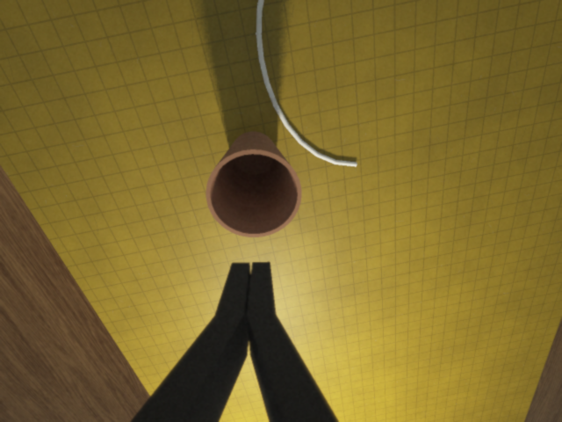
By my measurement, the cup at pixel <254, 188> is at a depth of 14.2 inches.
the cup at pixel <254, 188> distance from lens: 14.2 inches.
